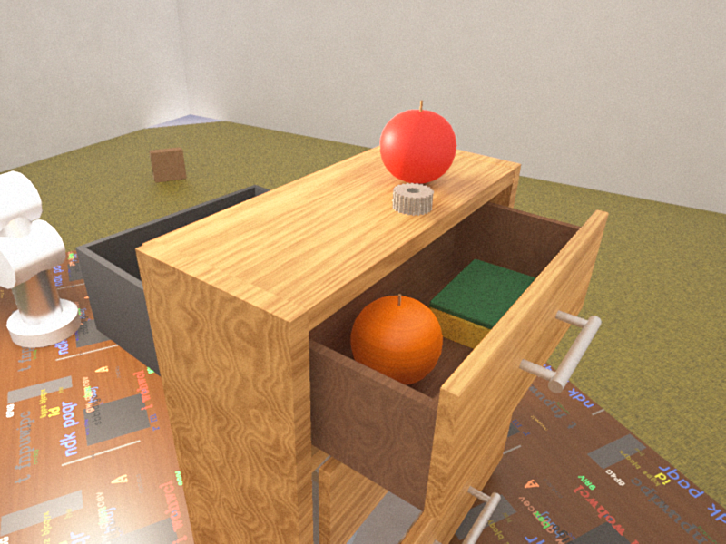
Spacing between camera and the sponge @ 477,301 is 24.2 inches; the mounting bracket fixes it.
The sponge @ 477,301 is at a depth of 24.2 inches.
